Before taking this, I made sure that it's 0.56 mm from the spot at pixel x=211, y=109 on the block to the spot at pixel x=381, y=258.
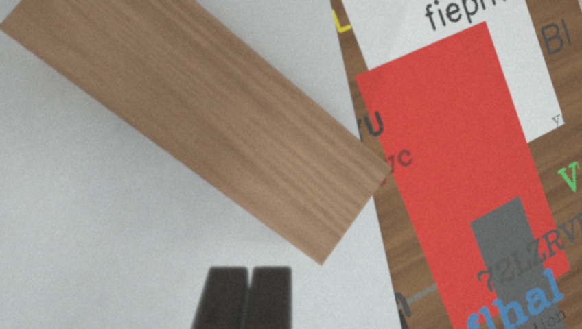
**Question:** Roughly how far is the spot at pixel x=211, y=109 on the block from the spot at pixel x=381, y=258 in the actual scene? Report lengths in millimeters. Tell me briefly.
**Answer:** Roughly 109 mm. The 0.56 mm figure must have the wrong number or unit.

